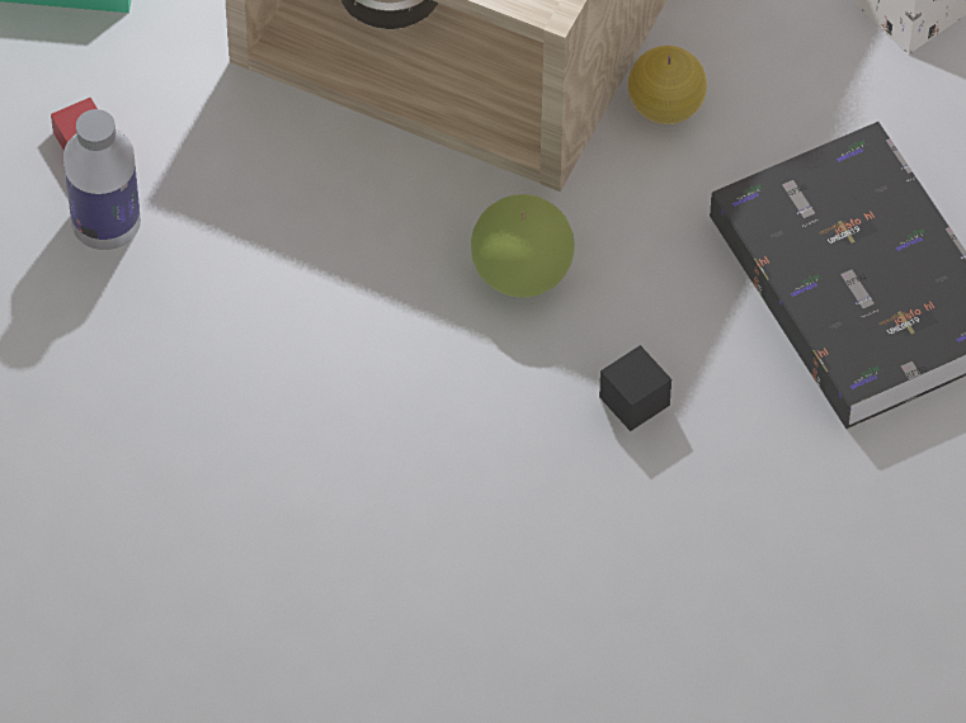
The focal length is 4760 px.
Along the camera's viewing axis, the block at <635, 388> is 12 ft out.
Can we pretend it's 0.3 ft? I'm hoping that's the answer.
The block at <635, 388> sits 12 ft from the camera.
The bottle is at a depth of 12 ft.
